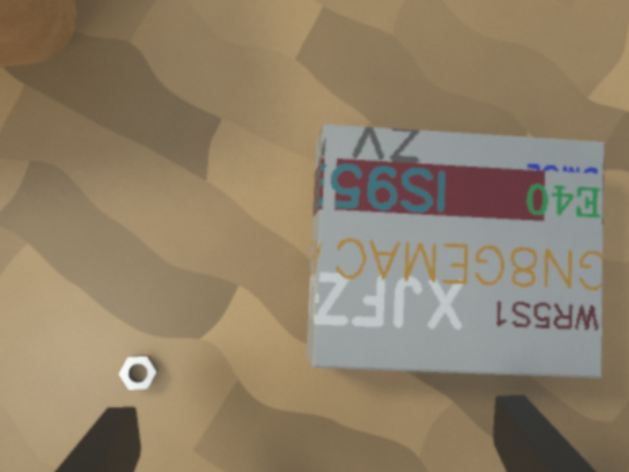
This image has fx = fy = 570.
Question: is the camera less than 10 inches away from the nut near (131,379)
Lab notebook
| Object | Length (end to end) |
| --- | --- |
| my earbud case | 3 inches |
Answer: yes

